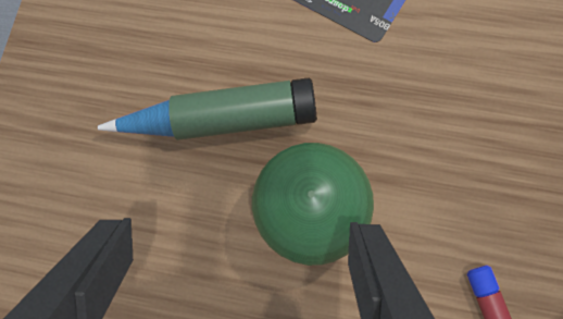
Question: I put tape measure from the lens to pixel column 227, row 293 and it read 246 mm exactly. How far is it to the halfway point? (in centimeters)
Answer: It works out to 12.3 cm.

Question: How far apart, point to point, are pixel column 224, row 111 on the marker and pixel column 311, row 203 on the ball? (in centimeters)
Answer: Straight line: 6.6 cm.

